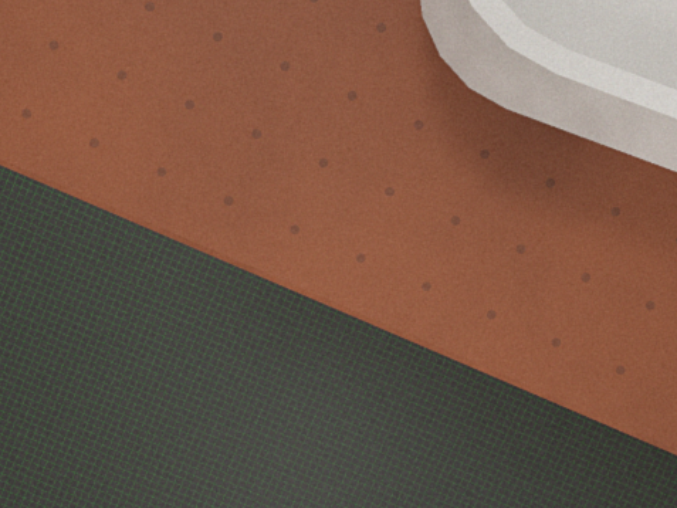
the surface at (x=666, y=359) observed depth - 22.3 cm
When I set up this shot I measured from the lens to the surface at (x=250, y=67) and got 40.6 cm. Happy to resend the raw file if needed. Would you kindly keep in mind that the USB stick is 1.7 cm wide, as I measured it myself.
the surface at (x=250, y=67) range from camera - 40.6 cm
